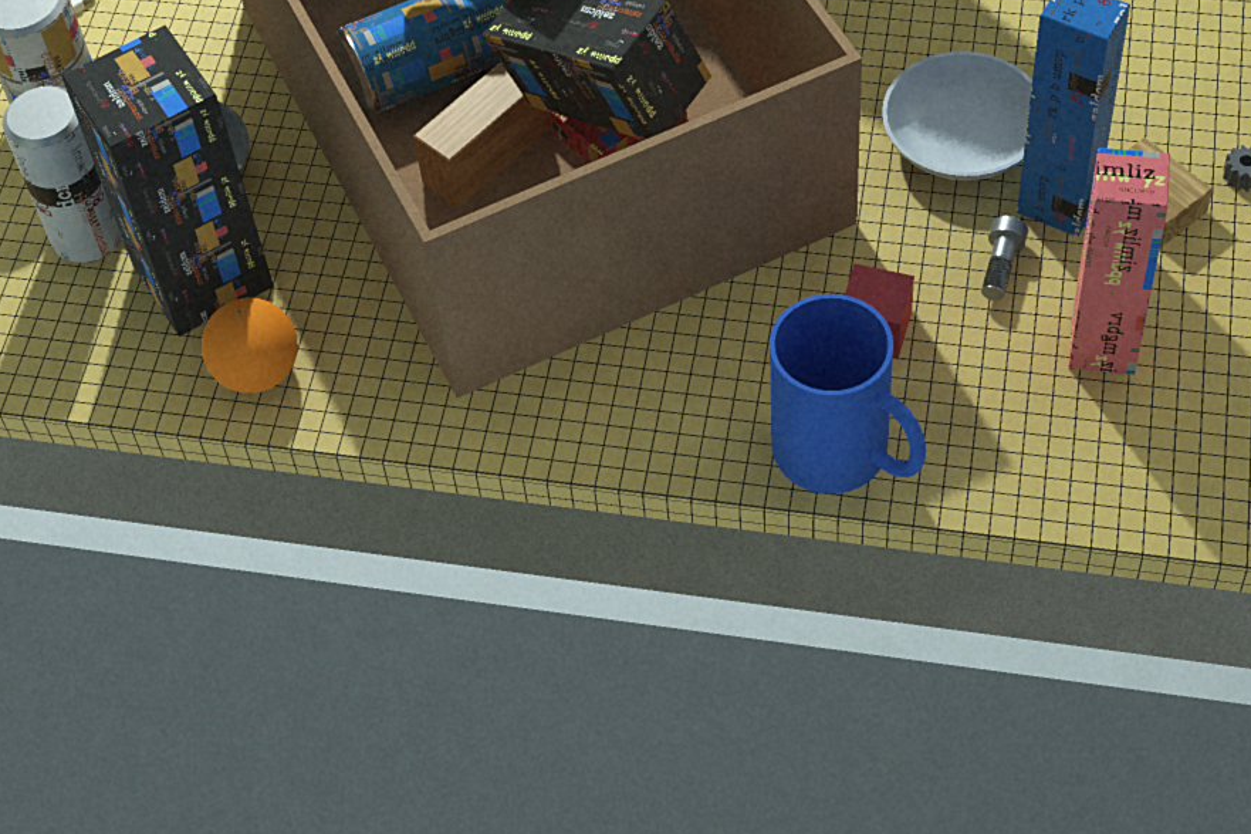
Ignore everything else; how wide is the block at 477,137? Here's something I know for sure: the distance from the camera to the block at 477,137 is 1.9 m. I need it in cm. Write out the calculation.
Depth: about 190.0 cm, as given
Opposite edges: (449, 106), (503, 168)
Apparent span = sqrt((503 - 449)^2 + (168 - 106)^2) = 82 px
Focal length: about 2410 px
Real span = depth * apparent span / focal length = 190.0 * 82 / 2410 = 6.5 cm
